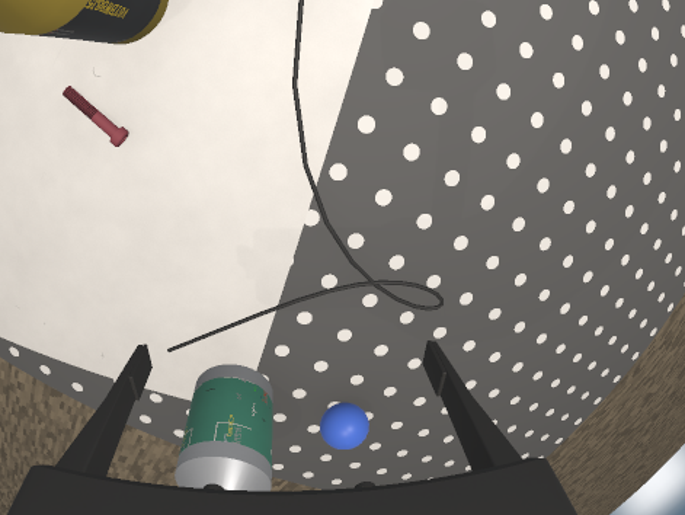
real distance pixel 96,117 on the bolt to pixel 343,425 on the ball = 27.5 centimetres
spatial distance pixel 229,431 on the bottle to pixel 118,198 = 16.6 centimetres
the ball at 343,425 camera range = 29.6 centimetres
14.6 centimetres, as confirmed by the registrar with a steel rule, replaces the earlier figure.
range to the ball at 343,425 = 14.6 centimetres
